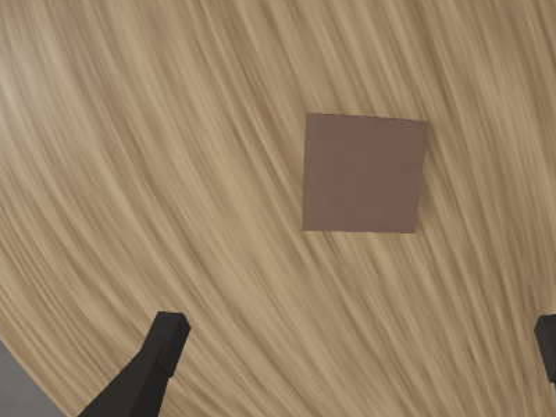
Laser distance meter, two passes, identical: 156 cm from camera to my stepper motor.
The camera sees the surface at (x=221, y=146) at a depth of 19 cm.
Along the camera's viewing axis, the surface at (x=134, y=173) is 20 cm out.
